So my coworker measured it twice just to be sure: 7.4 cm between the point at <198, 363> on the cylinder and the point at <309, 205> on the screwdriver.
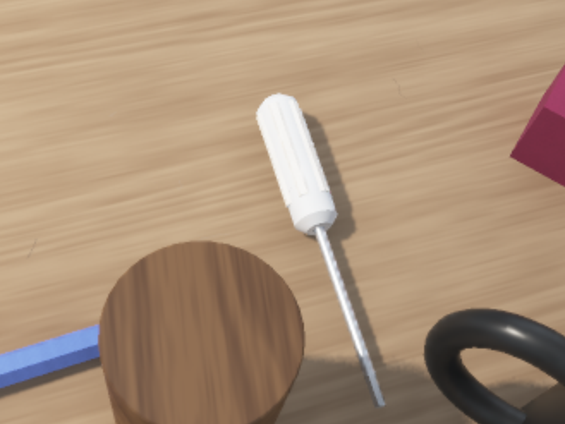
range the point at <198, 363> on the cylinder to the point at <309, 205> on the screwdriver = 7.4 cm
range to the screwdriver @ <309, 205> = 20 cm
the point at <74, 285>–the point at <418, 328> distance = 7.9 cm
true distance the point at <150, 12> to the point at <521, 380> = 13.2 cm
